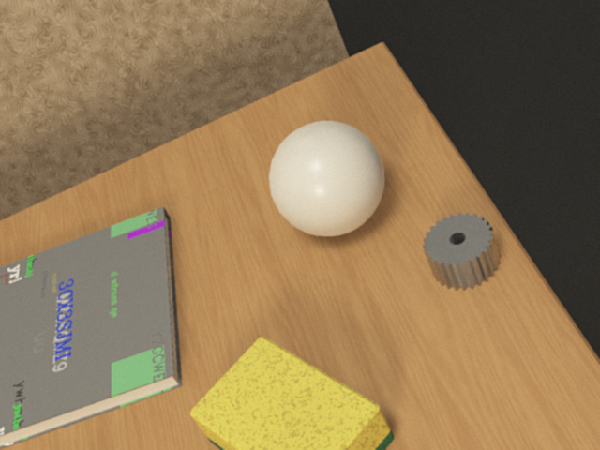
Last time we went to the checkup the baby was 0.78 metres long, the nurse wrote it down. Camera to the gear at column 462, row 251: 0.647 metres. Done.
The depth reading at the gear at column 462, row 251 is 0.647 metres.
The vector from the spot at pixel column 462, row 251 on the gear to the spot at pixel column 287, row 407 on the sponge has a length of 0.154 metres.
